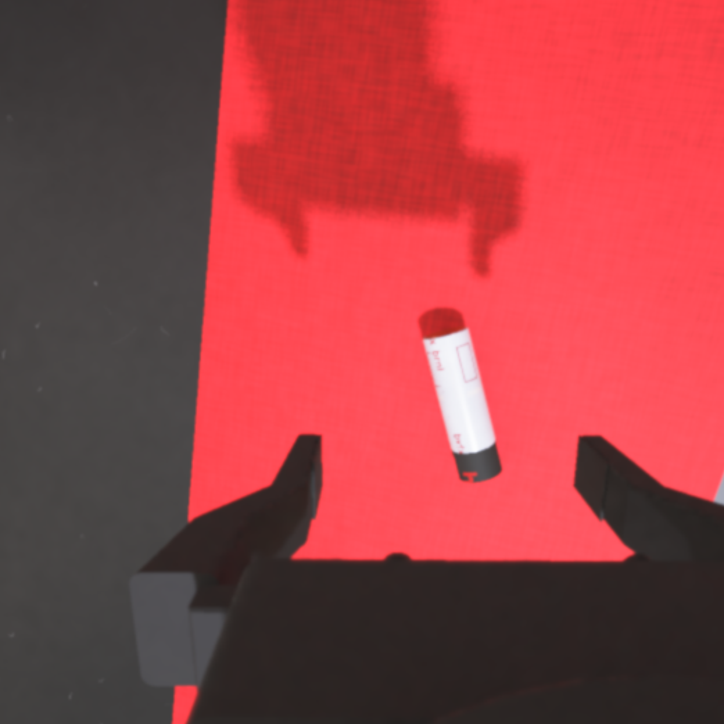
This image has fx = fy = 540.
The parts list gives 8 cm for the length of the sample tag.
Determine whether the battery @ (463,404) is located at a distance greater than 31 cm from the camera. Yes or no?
No
